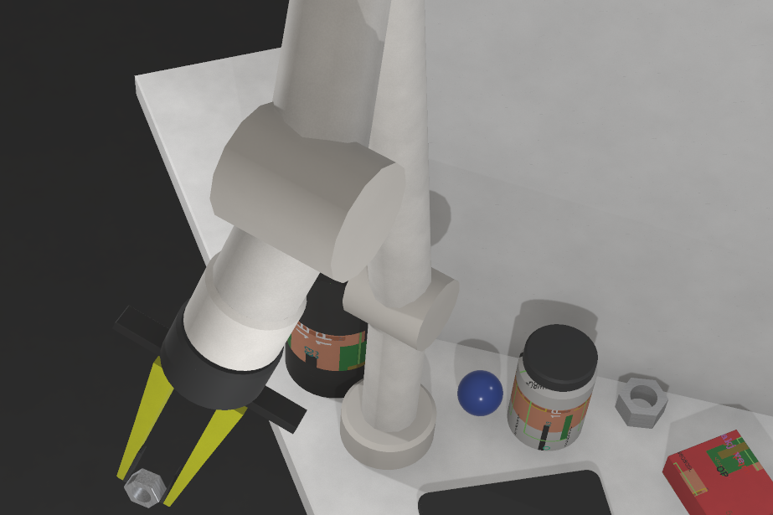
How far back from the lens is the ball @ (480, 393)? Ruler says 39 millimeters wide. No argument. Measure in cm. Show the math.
Physical size = 3.9 cm (as stated)
Edges: (457, 393), (502, 393)
Apparent size = 502 - 457 = 45 px
Focal length ≈ 1430 px
Depth = focal length · physical size / apparent size = 1430 · 3.9 / 45 = 123.9 cm
